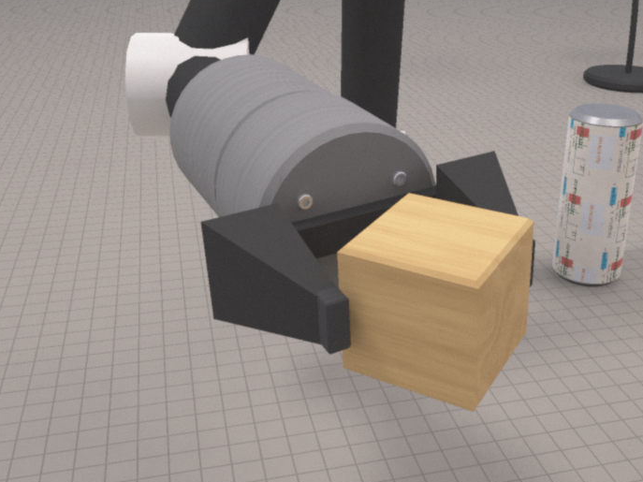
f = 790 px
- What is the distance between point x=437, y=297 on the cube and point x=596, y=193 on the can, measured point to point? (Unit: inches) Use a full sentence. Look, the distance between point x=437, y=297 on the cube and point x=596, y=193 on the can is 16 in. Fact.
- The 3D distance between point x=437, y=297 on the cube and point x=596, y=193 on the can comes to 16 in.
